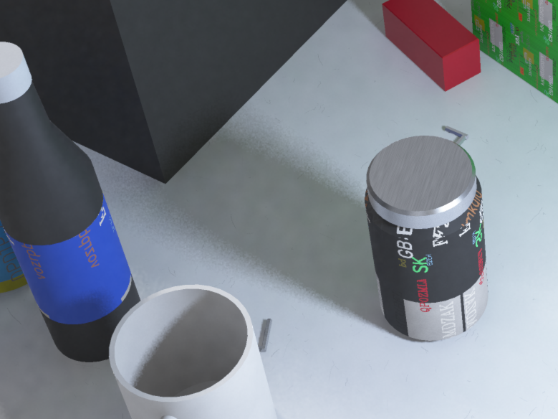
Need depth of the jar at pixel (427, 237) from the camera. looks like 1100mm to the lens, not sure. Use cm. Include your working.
Physical size ≈ 6.7 cm
Edge pixels: (370, 241), (483, 234)
Apparent size = √((483 − 370)² + (241 − 234)²) = 113 px
Focal length ≈ 1420 px
Distance from the camera = focal length × physical size ÷ apparent size = 1420 × 6.7 ÷ 113 = 84.2 cm
